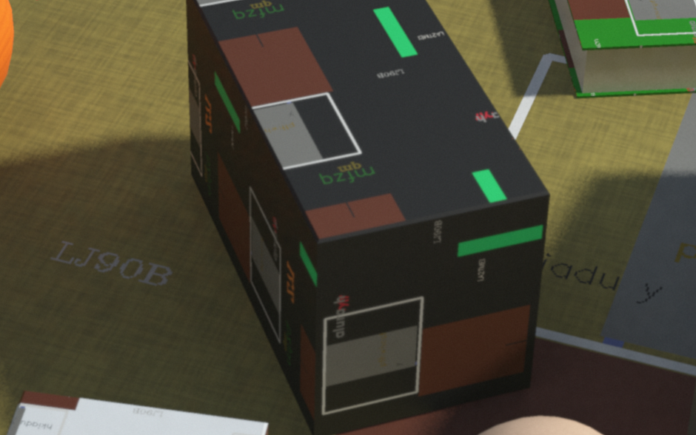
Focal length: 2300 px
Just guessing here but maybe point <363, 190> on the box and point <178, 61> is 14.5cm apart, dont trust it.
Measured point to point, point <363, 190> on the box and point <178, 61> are 17.9cm apart.
